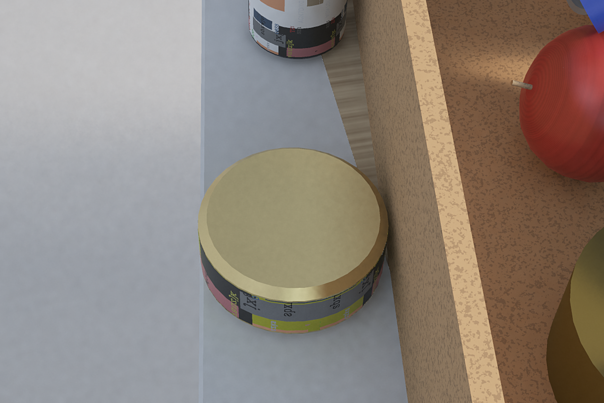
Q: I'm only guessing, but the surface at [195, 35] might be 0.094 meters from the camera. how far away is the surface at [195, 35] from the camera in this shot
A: approx. 1.464 meters
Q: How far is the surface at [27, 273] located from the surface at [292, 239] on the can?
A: approx. 0.811 meters
